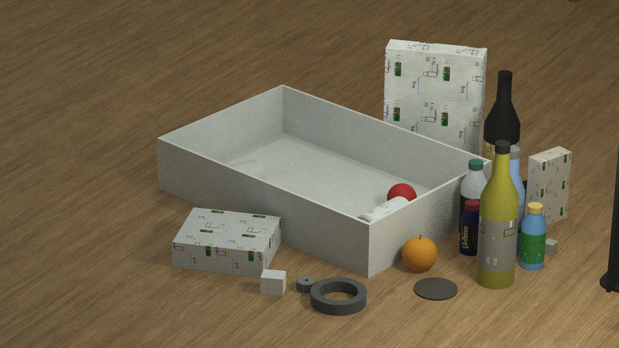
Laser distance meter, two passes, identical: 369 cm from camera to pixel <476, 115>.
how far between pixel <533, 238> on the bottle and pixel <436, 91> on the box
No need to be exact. 44 cm
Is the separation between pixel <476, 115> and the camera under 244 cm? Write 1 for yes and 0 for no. 0
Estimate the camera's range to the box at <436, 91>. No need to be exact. 369 cm
